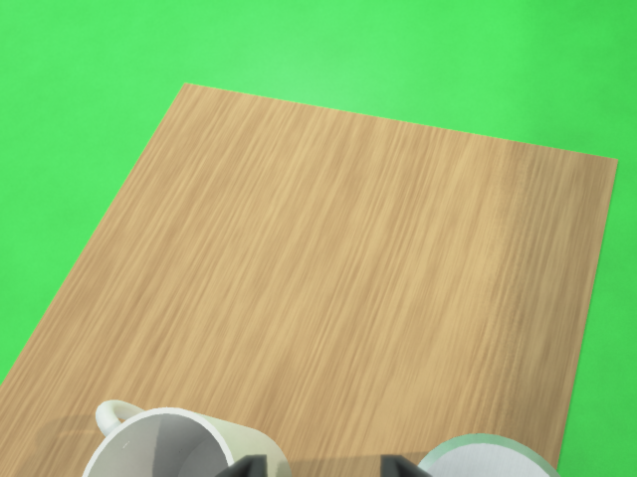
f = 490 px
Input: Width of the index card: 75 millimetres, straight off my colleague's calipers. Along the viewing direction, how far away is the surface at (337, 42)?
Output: Around 480 millimetres
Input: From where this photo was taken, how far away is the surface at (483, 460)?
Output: Around 191 millimetres
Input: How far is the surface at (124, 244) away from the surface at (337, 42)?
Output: Around 278 millimetres
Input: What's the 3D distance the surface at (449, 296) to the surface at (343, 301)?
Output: Around 75 millimetres
